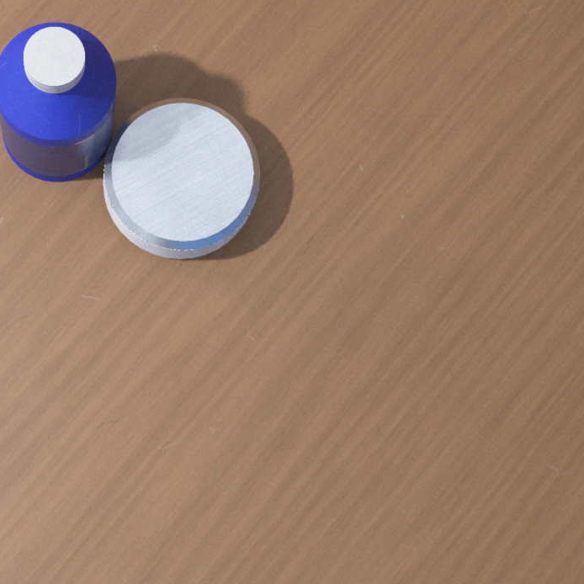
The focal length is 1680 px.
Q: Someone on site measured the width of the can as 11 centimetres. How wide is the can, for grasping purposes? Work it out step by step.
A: True size ≈ 11.0 cm, as given
Answer: 11.0 cm
